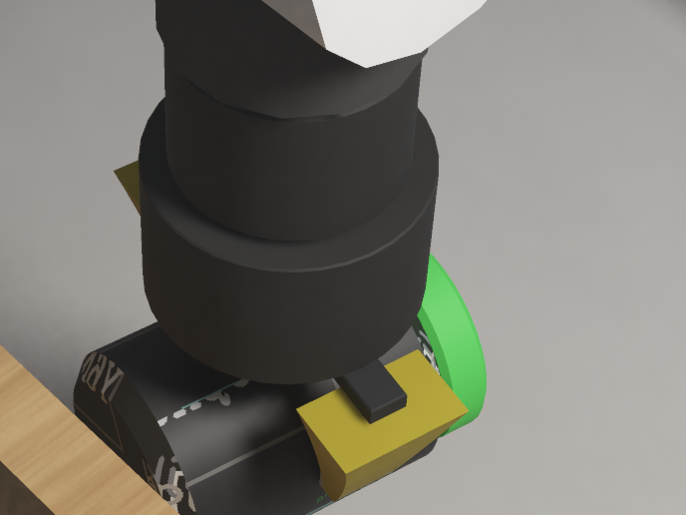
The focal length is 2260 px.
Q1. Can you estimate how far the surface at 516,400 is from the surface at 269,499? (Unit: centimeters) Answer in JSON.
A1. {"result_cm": 22.6}

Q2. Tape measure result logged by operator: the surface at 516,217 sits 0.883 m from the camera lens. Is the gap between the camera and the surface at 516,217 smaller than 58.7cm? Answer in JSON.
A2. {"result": false}

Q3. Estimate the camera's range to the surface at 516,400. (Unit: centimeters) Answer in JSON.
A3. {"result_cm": 83.2}

